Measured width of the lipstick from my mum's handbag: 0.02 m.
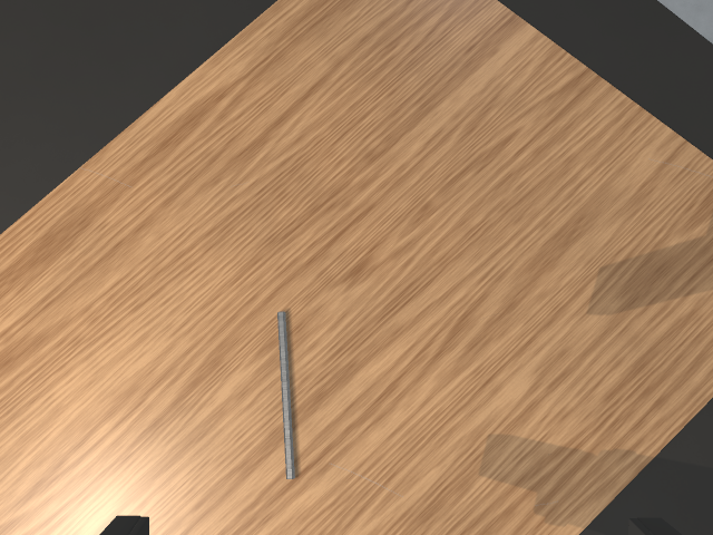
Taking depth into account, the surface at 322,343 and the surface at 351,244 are 0.04 m apart.
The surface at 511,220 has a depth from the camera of 0.26 m.
